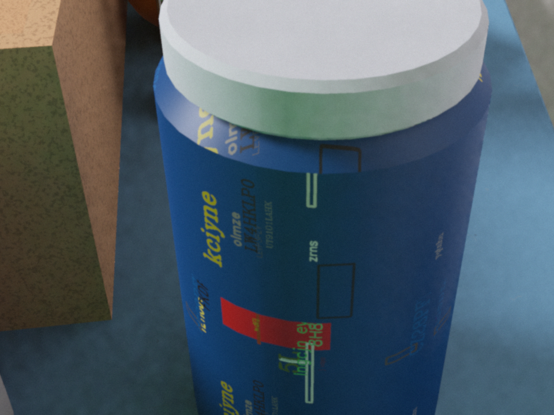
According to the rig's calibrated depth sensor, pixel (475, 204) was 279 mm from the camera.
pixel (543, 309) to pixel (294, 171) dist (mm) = 138
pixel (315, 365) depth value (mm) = 162
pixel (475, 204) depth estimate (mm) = 279
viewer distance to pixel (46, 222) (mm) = 215
